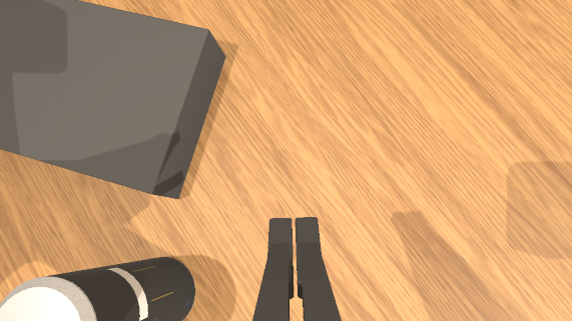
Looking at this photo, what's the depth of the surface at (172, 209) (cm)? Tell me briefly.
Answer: It's 32 cm away.
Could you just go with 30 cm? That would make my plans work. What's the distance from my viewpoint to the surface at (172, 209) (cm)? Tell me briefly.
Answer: Its depth is about 32 cm.
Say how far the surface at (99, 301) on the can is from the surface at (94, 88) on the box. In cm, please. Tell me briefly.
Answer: Straight line: 17 cm.
